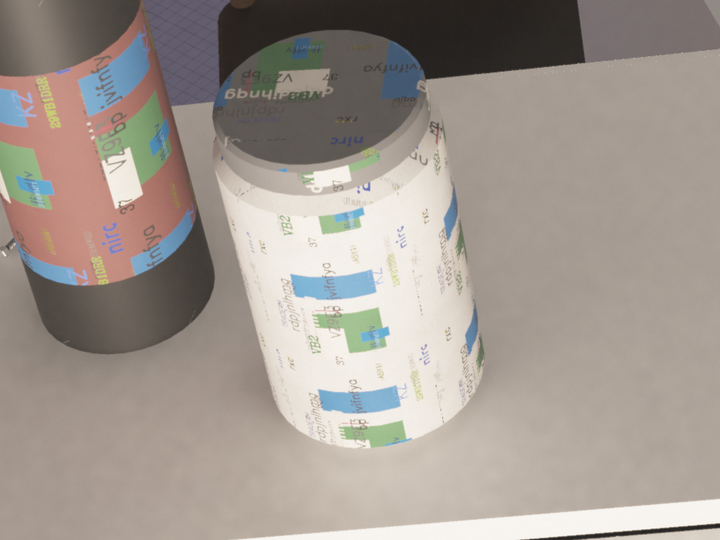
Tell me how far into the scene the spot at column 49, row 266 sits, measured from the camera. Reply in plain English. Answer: The spot at column 49, row 266 sits 111.4 cm from the camera.
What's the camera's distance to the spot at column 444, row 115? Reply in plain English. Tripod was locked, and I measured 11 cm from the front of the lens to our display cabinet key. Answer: Seen from the camera, the spot at column 444, row 115 lies at a depth of 121.7 cm.
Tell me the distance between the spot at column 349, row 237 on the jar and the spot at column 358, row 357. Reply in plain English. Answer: The direct distance between the spot at column 349, row 237 on the jar and the spot at column 358, row 357 works out to 6.1 cm.
